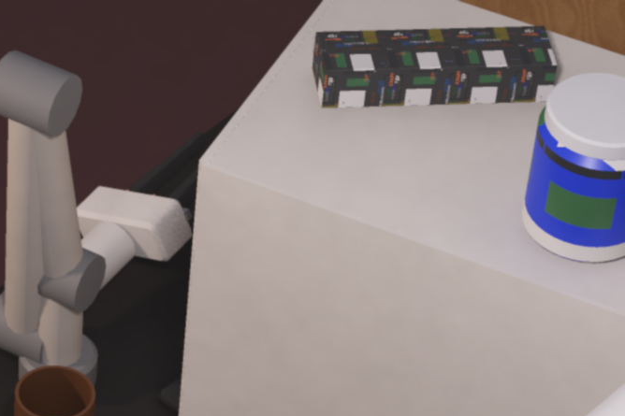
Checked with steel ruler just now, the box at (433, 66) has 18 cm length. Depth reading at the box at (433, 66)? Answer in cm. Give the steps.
Real size ~ 18.0 cm (as stated)
Edges: (312, 70), (556, 63)
Size in the image = sqrt((556 - 312)**2 + (70 - 63)**2) = 244 px
Focal length ~ 3090 px
Distance from the camera = focal length * real size / size in the image = 3090 * 18.0 / 244 = 228.0 cm
